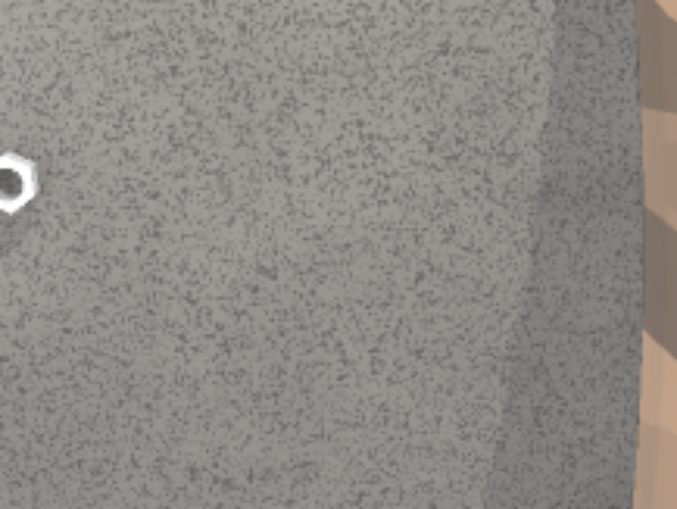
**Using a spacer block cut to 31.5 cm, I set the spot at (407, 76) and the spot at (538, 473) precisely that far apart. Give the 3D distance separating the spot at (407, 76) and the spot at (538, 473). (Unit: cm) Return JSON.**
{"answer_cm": 31.5}

